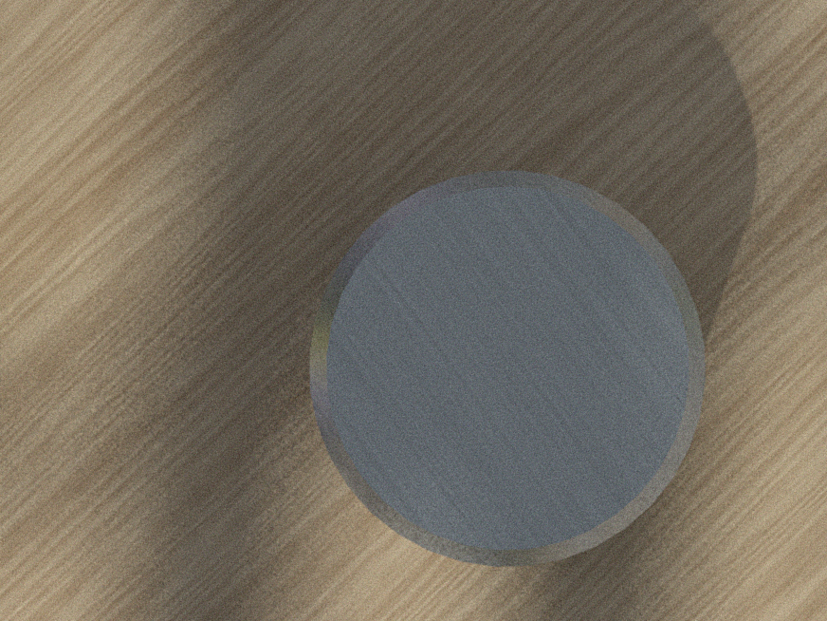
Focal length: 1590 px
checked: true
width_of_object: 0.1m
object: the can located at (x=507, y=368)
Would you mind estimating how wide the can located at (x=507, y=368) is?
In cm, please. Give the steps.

Actual size ≈ 10.0 cm (given)
There's nothing to calculate: the width is 10.0 cm.
